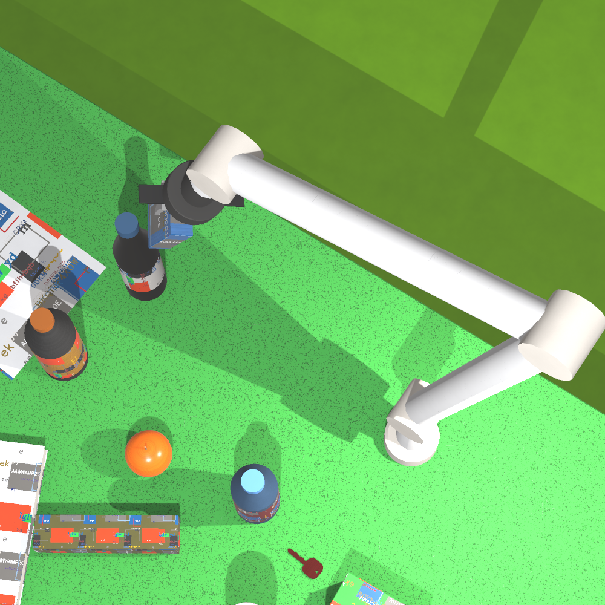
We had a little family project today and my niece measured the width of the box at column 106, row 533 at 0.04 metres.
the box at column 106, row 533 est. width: 0.04 metres
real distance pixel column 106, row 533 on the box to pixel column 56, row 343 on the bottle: 0.21 metres
